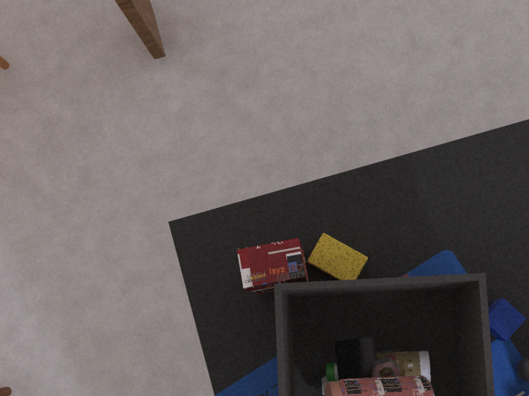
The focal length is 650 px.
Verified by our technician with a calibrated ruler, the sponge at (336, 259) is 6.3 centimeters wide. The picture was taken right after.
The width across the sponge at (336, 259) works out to 6.3 centimeters.
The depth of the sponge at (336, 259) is 120 centimeters.
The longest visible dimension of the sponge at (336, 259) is 9.6 centimeters.
